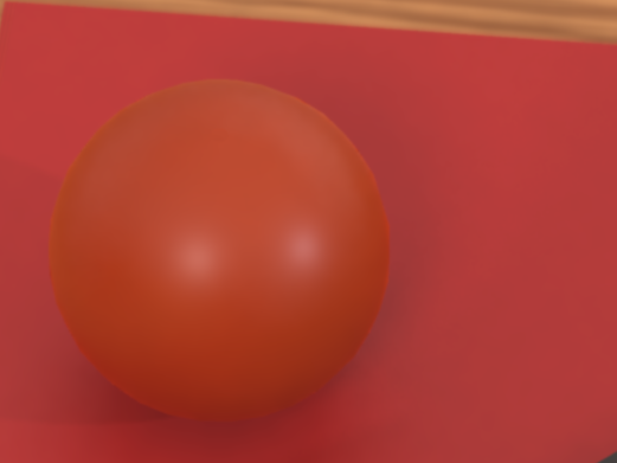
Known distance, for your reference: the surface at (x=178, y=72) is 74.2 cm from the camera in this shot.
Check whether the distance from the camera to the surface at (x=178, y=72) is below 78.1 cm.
yes
